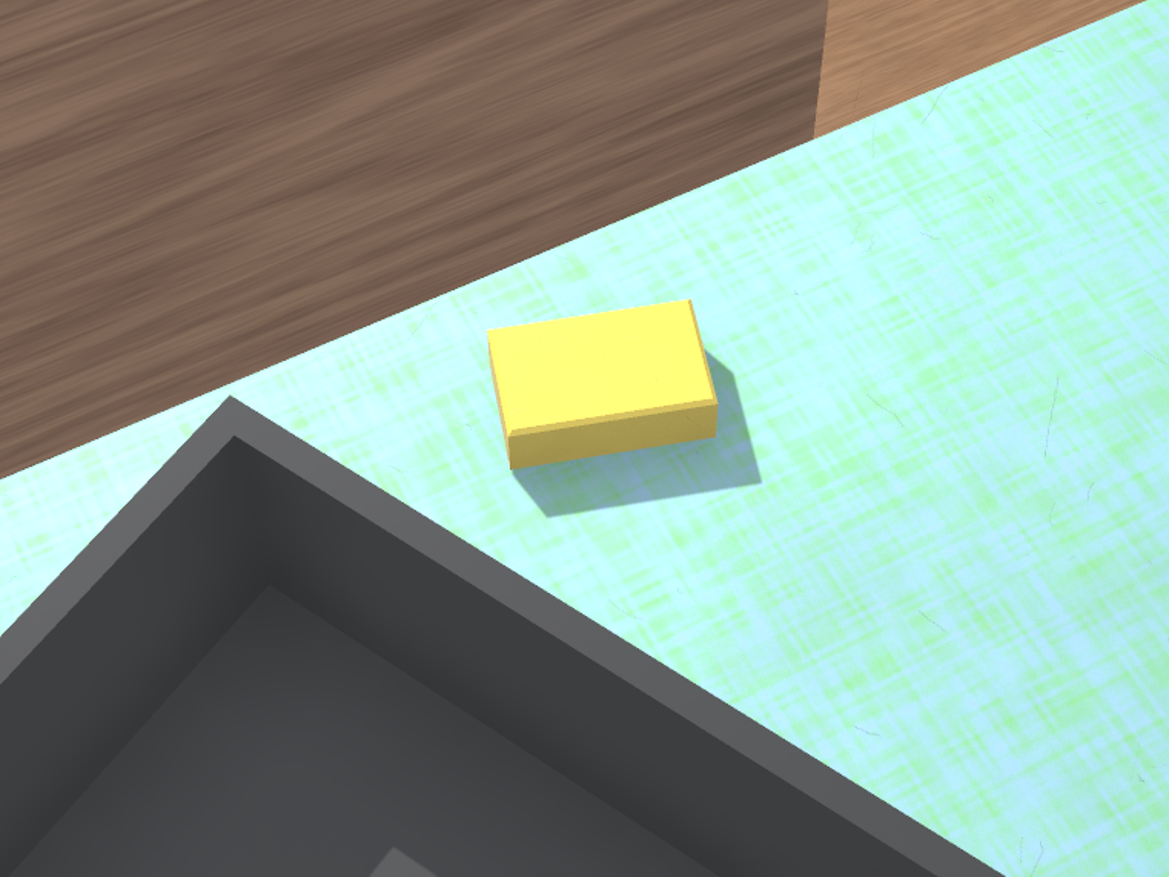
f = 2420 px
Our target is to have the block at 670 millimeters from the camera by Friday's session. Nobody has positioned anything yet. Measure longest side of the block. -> 58 millimeters.
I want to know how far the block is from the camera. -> 649 millimeters.
